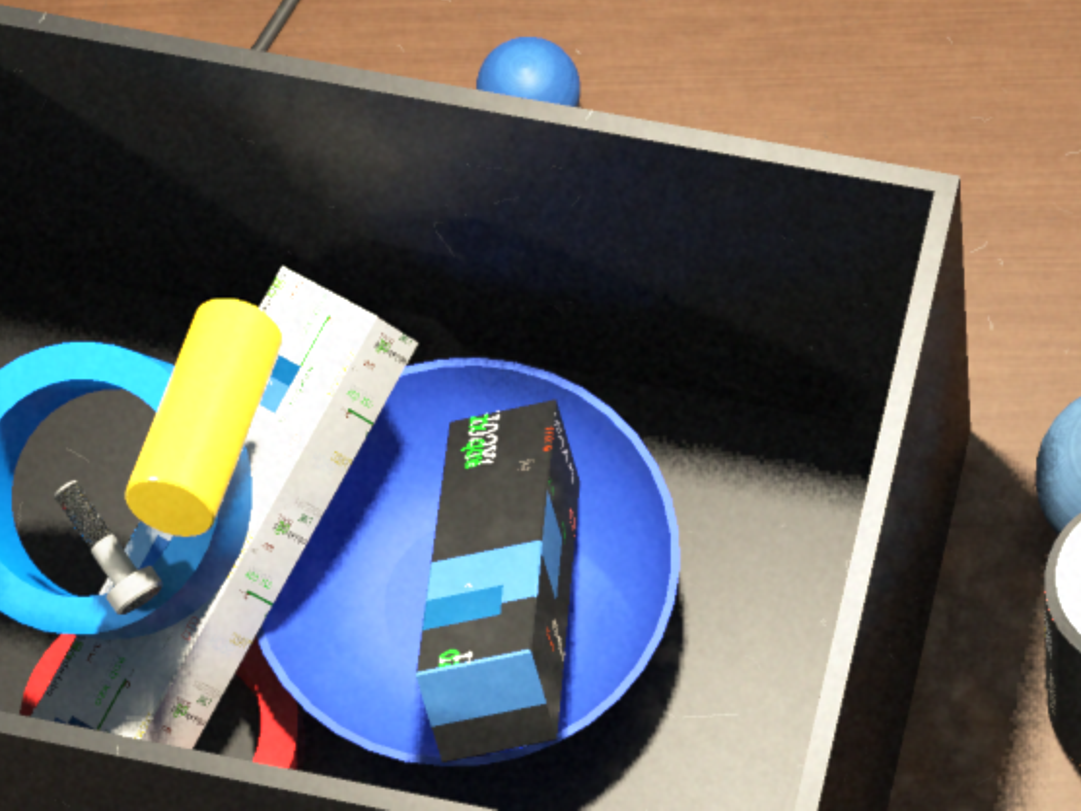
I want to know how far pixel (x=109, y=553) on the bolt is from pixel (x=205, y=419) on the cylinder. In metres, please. Approximately 0.06 m
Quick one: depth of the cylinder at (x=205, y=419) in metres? Approximately 2.18 m
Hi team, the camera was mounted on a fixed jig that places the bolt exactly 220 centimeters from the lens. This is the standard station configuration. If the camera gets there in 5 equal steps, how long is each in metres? 0.44 m
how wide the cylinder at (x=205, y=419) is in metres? Approximately 0.03 m
